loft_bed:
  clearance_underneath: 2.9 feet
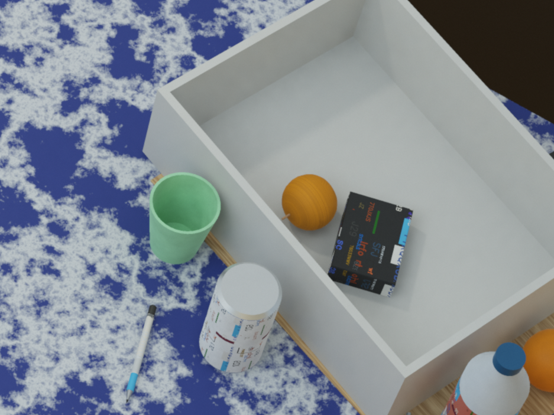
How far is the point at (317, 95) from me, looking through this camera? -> The point at (317, 95) sits 8.9 feet from the camera.
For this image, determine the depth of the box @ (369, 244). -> In camera coordinates, the box @ (369, 244) has a depth of 8.5 feet.
